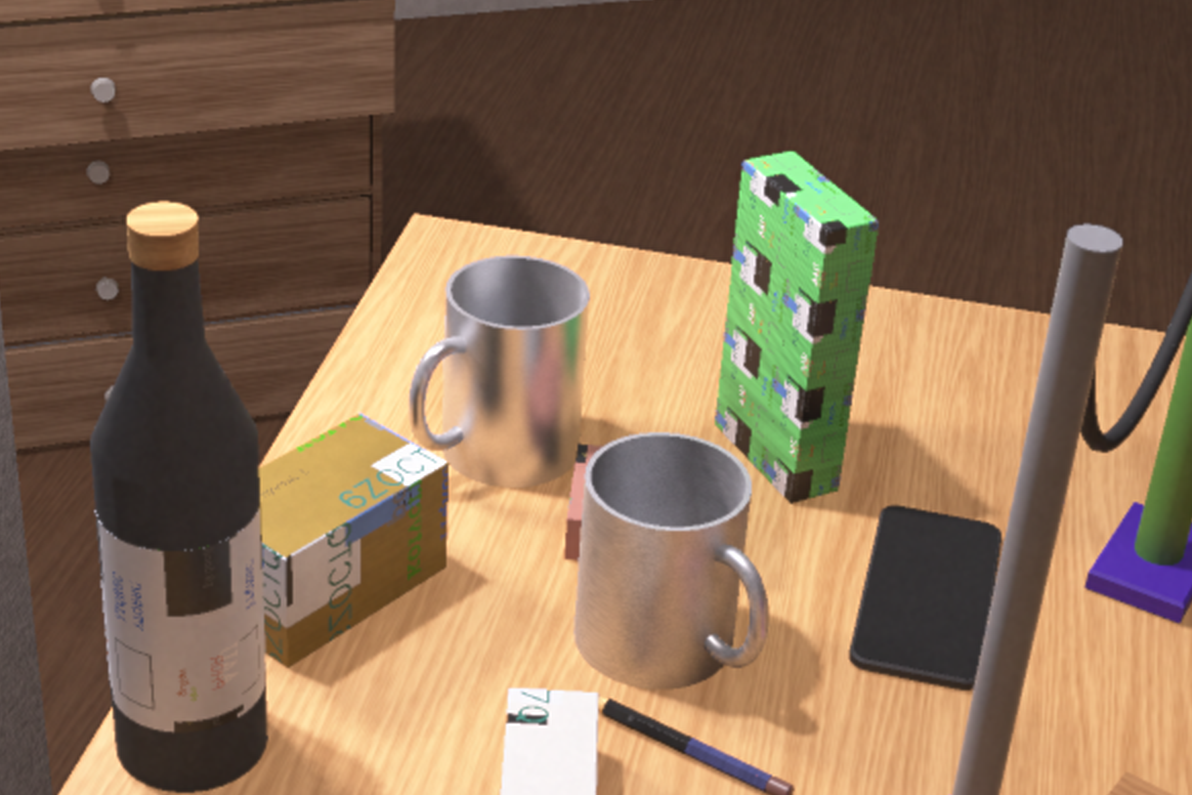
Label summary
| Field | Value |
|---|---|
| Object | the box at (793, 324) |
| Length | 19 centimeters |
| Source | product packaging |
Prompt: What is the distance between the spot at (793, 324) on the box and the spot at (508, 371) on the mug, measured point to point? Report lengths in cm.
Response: 16 centimeters

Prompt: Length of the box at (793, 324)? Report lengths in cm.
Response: 19 centimeters

